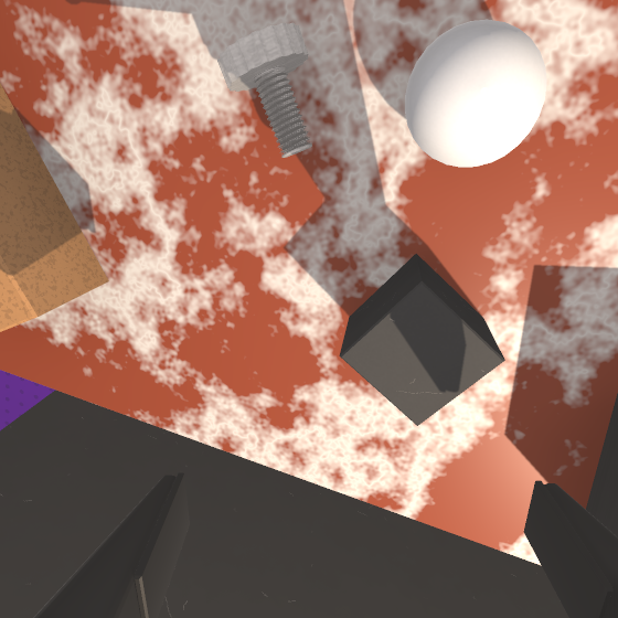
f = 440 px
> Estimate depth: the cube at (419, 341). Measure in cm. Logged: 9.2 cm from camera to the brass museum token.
12.2
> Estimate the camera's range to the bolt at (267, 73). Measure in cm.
11.9
